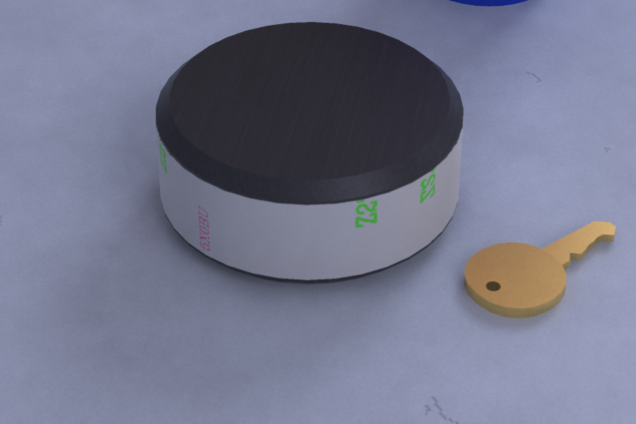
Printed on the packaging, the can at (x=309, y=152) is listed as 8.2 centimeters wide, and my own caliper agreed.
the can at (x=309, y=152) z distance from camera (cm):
44
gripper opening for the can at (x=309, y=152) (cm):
8.2
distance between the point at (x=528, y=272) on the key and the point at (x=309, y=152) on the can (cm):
6.8
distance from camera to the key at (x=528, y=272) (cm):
45
